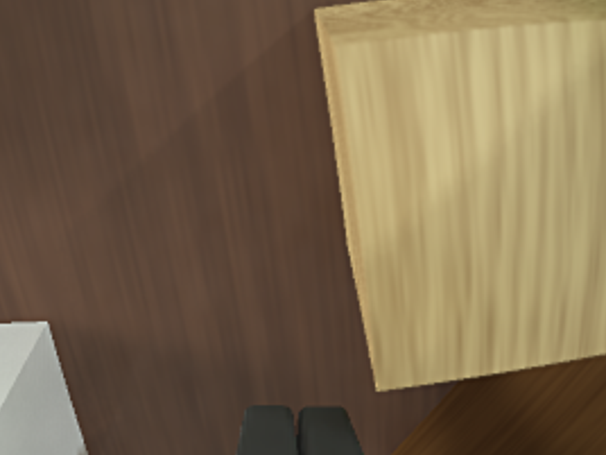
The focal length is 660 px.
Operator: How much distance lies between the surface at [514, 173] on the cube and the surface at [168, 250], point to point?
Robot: 0.078 m.
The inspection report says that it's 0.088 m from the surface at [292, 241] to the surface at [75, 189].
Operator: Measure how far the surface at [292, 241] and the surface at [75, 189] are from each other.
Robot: 0.088 m.
